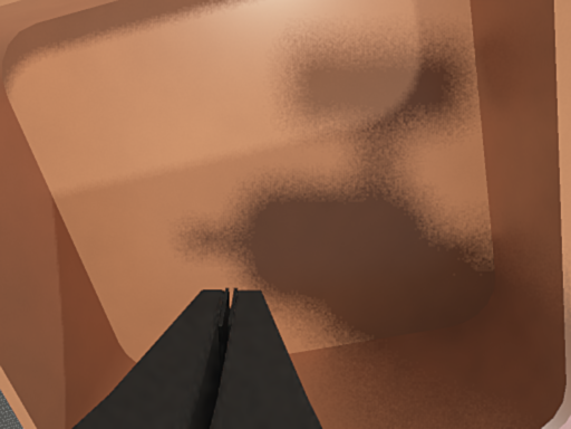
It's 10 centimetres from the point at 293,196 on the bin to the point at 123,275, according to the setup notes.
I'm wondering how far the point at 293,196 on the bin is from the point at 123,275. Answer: 10 centimetres
